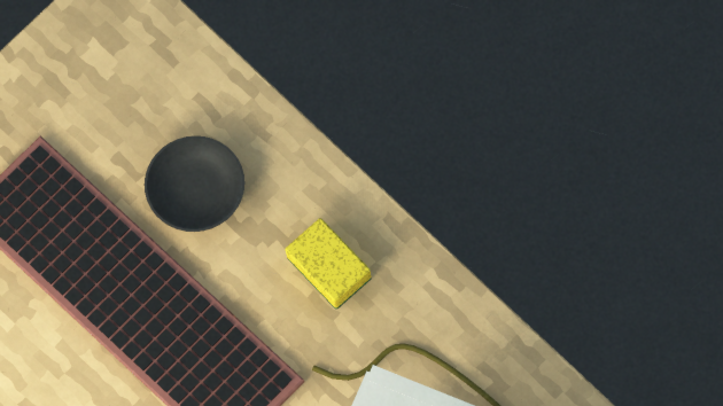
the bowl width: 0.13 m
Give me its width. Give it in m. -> 0.13 m
